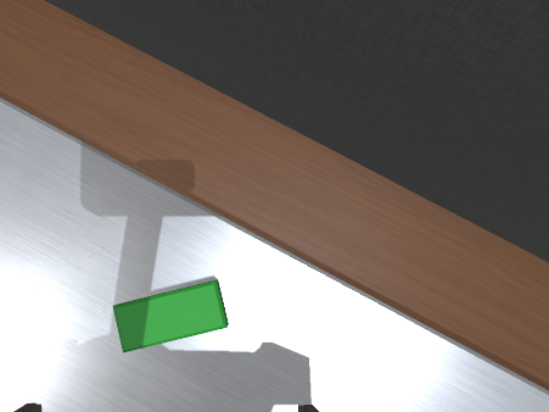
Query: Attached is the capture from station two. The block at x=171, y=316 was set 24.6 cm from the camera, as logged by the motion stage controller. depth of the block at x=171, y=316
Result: 24.6 cm
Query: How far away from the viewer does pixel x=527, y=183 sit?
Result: about 90 cm
